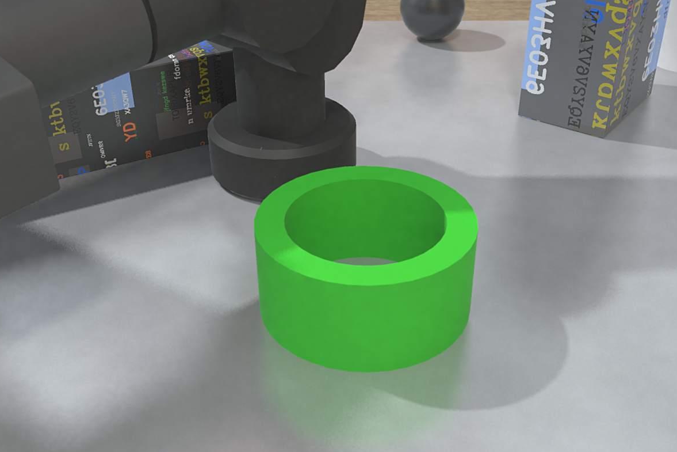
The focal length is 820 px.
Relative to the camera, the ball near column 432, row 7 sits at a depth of 69 cm.
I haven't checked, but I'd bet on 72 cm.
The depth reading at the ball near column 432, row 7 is 69 cm.
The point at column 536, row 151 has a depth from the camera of 54 cm.
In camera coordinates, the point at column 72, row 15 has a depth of 34 cm.
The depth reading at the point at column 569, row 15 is 53 cm.
